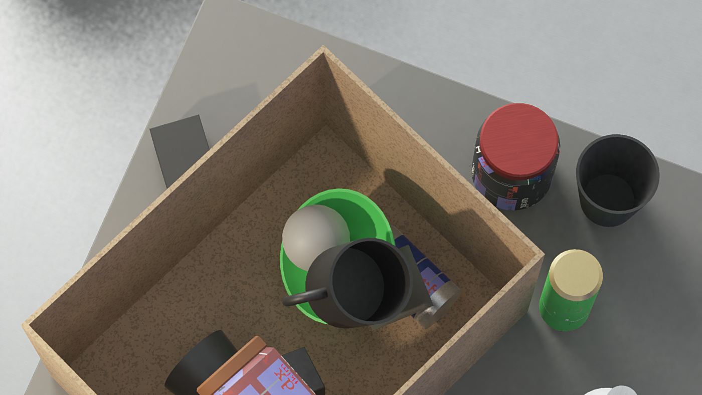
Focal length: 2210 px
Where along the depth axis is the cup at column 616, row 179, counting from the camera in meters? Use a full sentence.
Measured from the camera, the cup at column 616, row 179 is 2.35 meters away.
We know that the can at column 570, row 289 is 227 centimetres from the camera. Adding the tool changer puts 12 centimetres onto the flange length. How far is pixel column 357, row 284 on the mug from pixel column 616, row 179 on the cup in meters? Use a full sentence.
As the crow flies, pixel column 357, row 284 on the mug to pixel column 616, row 179 on the cup is 0.35 meters.
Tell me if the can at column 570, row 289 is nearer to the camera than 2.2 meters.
No.
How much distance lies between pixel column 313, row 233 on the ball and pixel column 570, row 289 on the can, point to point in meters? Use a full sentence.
Between pixel column 313, row 233 on the ball and pixel column 570, row 289 on the can, the distance is 0.27 meters.
